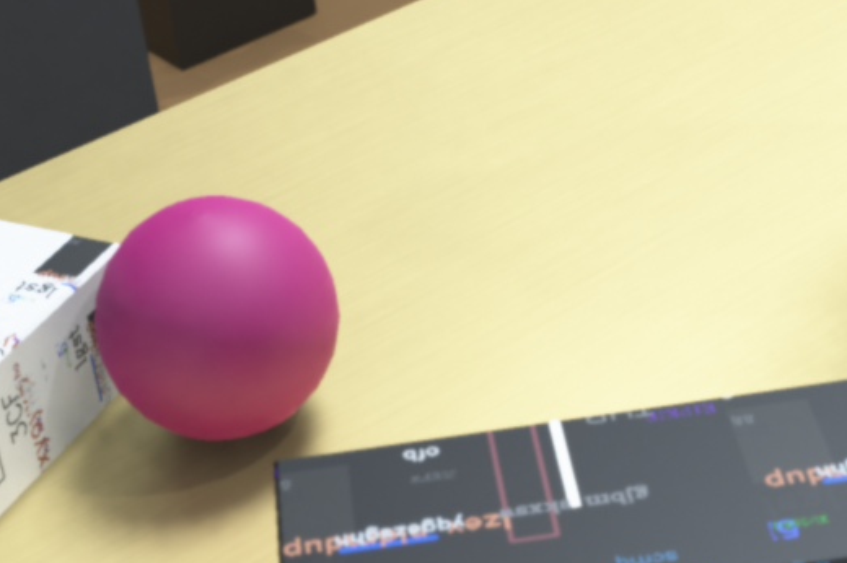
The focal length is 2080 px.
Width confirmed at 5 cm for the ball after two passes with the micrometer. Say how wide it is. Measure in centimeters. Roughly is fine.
5
